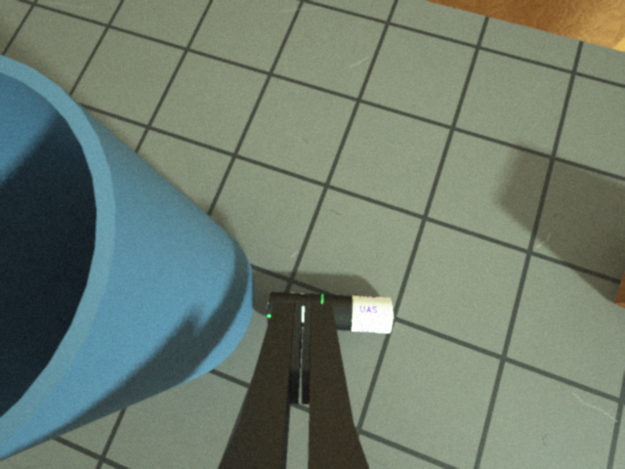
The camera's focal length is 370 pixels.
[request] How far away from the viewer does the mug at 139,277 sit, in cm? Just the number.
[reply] 6.5
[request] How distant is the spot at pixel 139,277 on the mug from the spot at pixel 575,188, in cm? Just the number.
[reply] 18.5
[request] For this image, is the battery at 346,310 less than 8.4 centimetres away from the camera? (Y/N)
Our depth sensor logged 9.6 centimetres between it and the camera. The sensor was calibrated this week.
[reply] N
